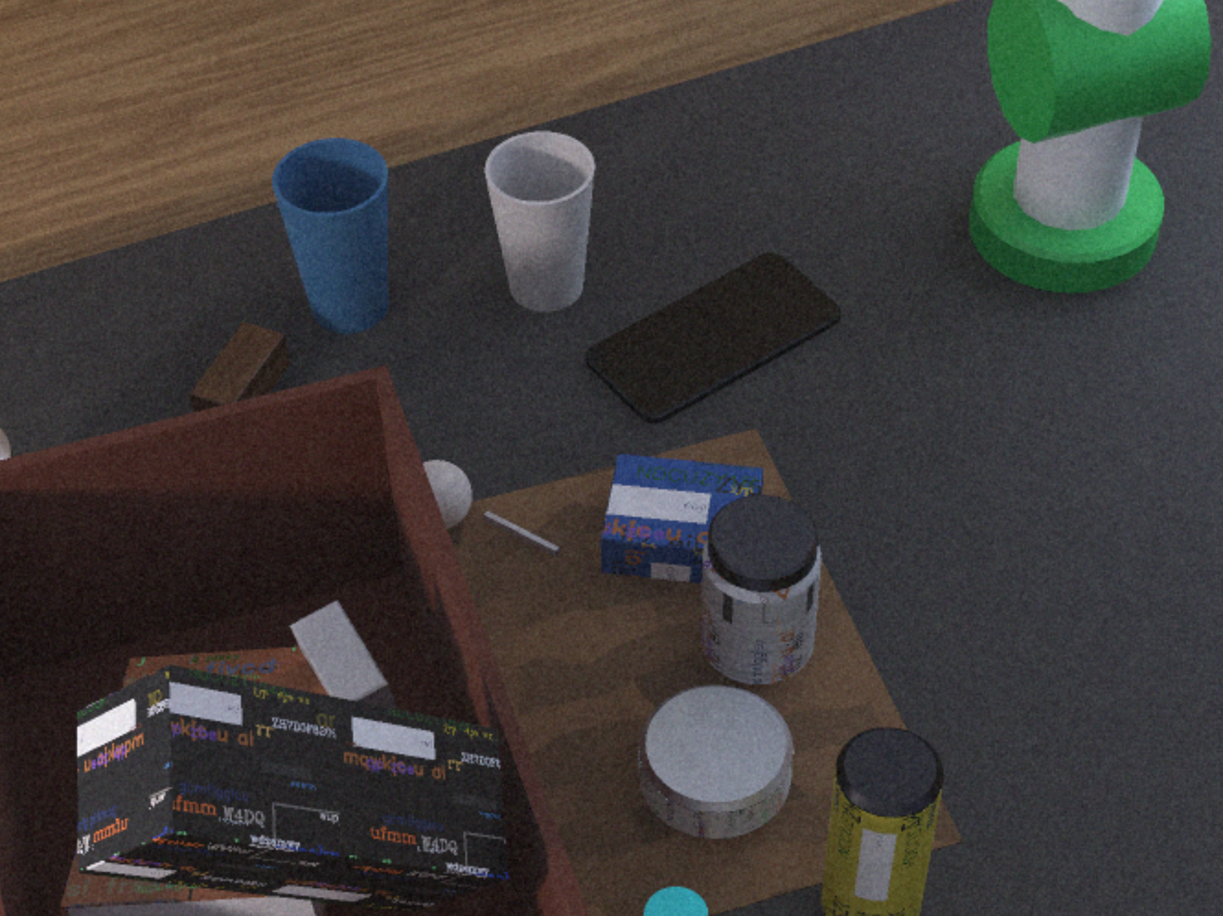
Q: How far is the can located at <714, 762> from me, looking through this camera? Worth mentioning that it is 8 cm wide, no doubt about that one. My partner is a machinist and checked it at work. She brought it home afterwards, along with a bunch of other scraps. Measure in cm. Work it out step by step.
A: Actual span = 8.0 cm (given)
Opposite edges: (639, 761), (791, 761)
Span in pixels = 791 − 639 = 152 px
Focal length ≈ 2230 px
Depth = focal length × actual span / span in pixels = 2230 × 8.0 / 152 = 117.4 cm
